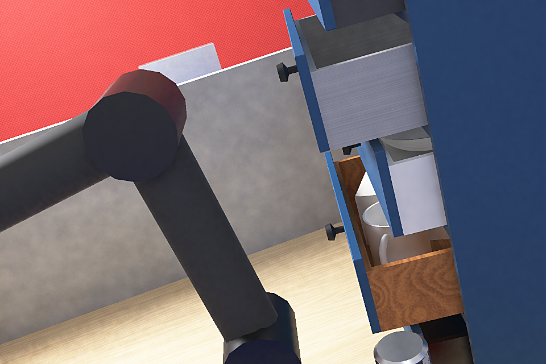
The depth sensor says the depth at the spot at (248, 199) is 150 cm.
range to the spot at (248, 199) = 150 cm
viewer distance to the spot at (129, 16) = 385.9 cm
